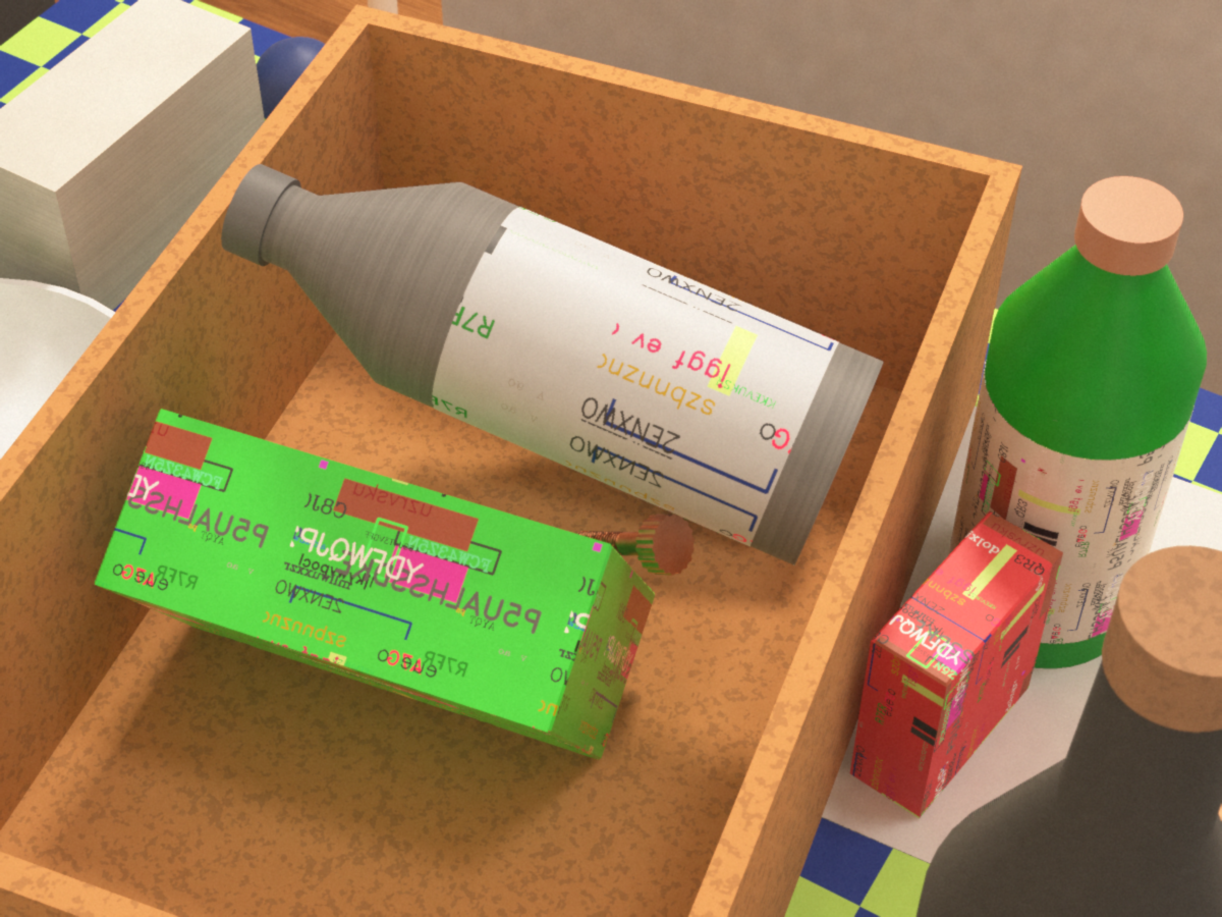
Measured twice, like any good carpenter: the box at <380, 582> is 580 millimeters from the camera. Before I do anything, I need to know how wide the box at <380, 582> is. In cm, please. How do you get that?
Depth = 58.0 cm (as stated)
Edge pixels: (346, 676), (409, 484)
Span in pixels = √((409 - 346)² + (676 - 484)²) = 202 px
Focal length ≈ 2100 px
Real span = depth × span in pixels / focal length = 58.0 × 202 / 2100 = 5.6 cm
